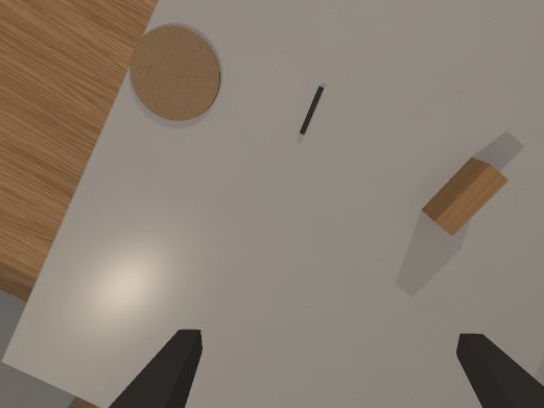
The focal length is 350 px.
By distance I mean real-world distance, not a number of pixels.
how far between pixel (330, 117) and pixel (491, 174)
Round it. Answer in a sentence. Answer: Measured point to point, pixel (330, 117) and pixel (491, 174) are 0.17 m apart.
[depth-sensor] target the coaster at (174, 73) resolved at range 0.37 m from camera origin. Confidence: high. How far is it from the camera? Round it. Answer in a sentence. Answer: The z-distance from the camera to the coaster at (174, 73) is 0.37 m.
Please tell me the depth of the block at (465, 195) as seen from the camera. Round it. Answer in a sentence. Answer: Measured from the camera, the block at (465, 195) is 0.34 m away.
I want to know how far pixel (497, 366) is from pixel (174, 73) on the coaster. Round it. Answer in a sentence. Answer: The straight-line distance between pixel (174, 73) on the coaster and pixel (497, 366) is 0.37 m.
